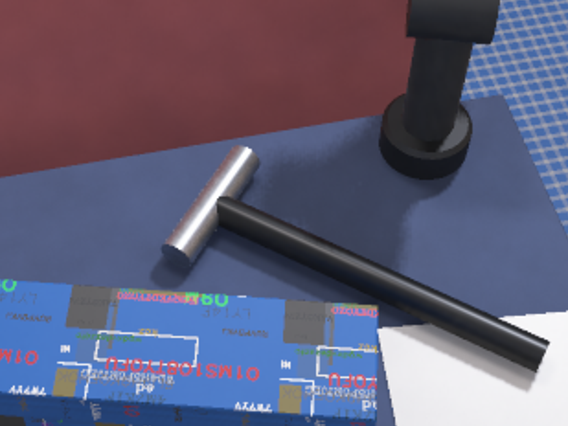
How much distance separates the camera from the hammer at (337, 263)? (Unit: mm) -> 897
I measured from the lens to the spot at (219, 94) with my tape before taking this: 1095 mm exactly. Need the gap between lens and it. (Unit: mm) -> 1095
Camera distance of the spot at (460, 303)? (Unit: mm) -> 879
